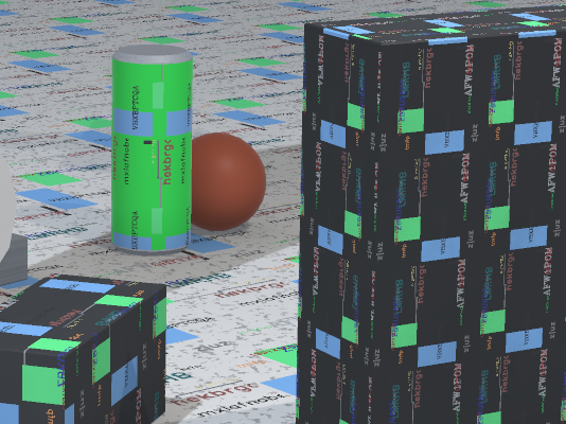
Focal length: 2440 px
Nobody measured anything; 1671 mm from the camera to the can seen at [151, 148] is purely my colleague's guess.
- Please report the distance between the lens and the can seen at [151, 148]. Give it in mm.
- ~1593 mm
